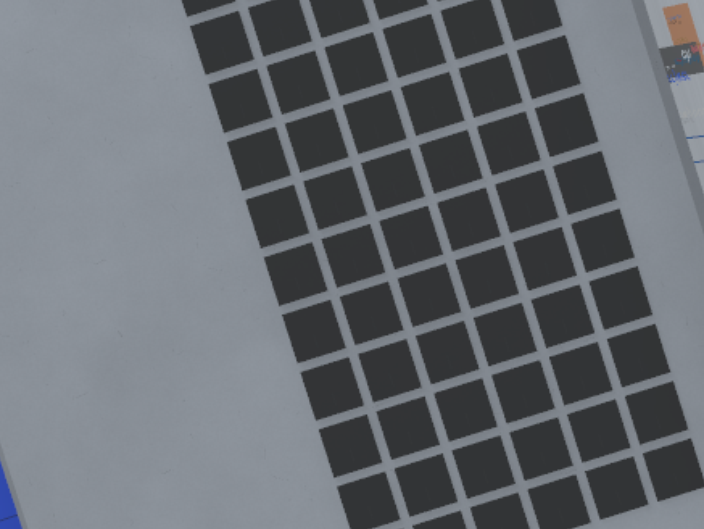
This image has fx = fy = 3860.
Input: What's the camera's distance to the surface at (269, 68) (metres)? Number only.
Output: 1.21
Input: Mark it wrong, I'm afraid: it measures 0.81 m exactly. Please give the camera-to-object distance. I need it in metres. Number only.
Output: 0.81
